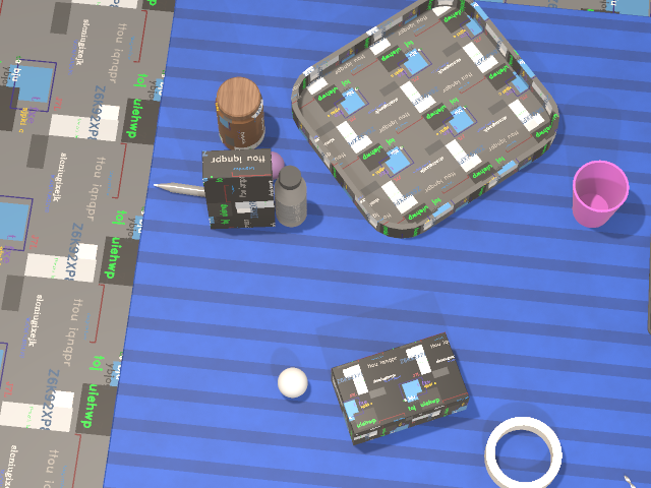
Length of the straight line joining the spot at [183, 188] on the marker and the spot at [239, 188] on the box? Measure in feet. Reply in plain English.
From the spot at [183, 188] on the marker to the spot at [239, 188] on the box it is 0.5 ft.
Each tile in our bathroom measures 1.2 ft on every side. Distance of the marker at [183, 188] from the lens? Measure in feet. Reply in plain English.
The distance from the camera to the marker at [183, 188] is 7.9 ft.
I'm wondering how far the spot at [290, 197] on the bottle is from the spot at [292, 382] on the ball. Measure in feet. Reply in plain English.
Going straight from the spot at [292, 382] on the ball to the spot at [290, 197] on the bottle covers 0.8 ft.
